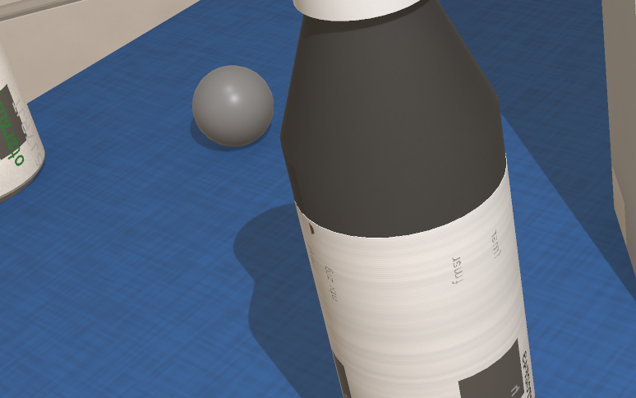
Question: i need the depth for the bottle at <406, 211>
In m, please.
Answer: 0.237 m

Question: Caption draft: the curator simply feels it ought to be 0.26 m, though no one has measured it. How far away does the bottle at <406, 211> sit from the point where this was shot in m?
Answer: 0.237 m

